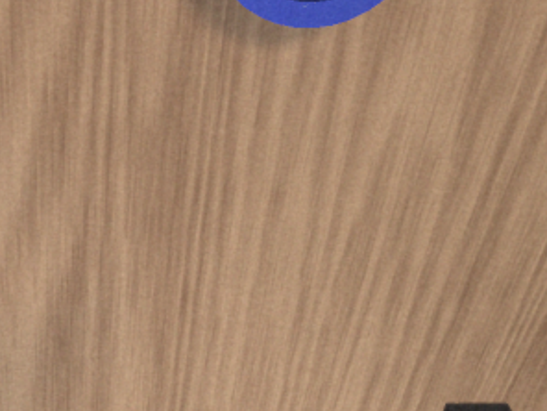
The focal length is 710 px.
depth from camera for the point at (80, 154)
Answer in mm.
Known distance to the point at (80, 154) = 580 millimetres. 580 millimetres
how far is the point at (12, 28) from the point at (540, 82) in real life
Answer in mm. 412 millimetres
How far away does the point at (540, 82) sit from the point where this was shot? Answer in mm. 591 millimetres
